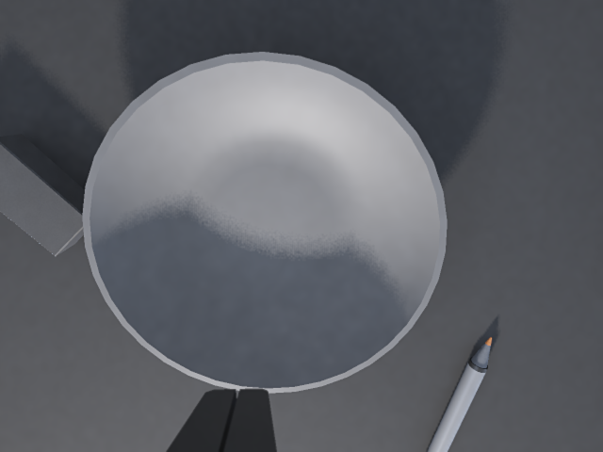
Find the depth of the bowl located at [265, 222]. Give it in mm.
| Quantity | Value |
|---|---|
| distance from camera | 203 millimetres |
According to the information above, 203 millimetres.
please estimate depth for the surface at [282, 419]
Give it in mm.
Depth: 253 millimetres.
